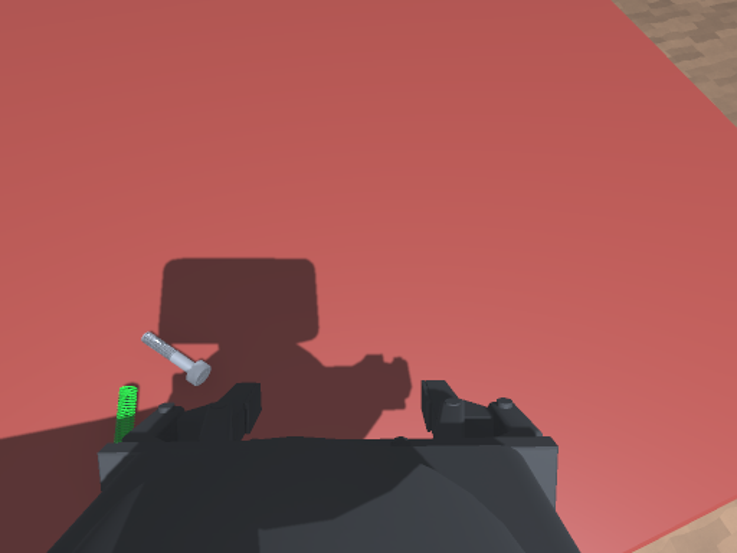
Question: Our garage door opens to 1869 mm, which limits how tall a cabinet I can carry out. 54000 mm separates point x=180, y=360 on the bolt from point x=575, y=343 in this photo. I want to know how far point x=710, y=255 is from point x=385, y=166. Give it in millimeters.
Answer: 210 mm.

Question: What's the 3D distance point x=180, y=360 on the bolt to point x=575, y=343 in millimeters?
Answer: I think there's been a mix-up: it looks like 206 mm, not 54000 mm.

